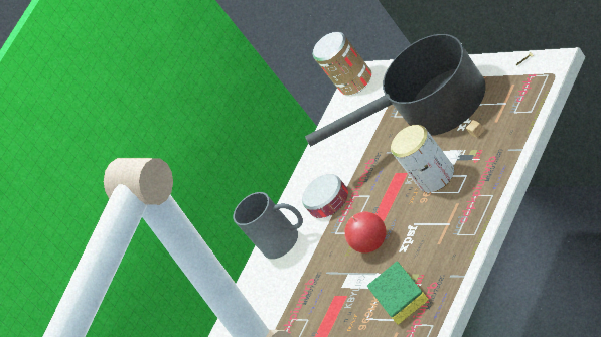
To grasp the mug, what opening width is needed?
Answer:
0.12 m.
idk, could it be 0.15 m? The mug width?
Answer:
0.12 m.
